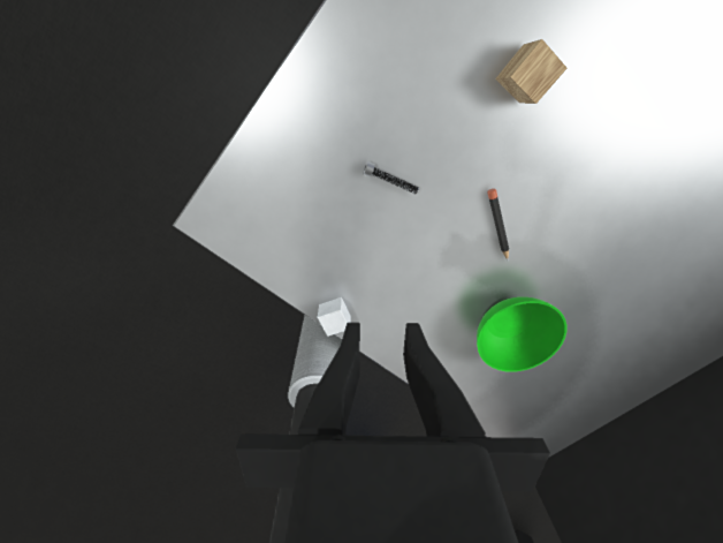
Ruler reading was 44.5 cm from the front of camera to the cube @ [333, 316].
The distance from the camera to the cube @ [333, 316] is 44.5 cm.
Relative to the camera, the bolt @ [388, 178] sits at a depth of 38.6 cm.
